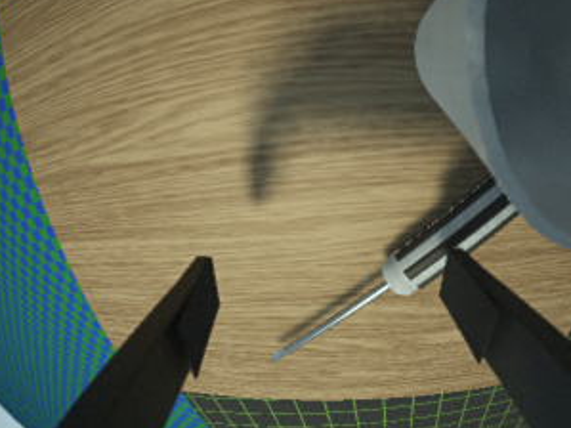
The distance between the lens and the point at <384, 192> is 143 mm.
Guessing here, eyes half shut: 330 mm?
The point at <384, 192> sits 143 mm from the camera.
